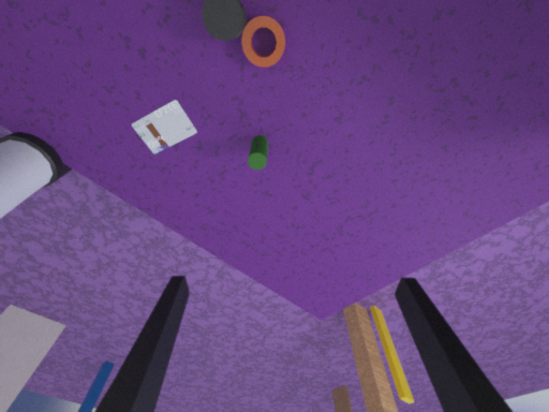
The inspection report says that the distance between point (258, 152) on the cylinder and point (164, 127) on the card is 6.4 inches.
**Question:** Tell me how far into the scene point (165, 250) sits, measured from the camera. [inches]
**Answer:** ~68.2 inches

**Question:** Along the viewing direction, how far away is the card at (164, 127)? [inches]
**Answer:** ~15.7 inches

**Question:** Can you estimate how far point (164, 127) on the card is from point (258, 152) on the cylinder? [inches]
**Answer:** 6.4 inches

